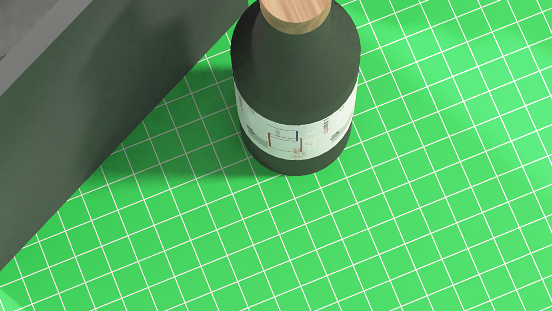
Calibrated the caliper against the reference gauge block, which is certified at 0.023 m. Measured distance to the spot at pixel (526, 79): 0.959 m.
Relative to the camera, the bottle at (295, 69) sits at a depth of 0.785 m.
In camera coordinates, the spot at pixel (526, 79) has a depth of 0.959 m.
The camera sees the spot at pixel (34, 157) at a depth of 0.838 m.
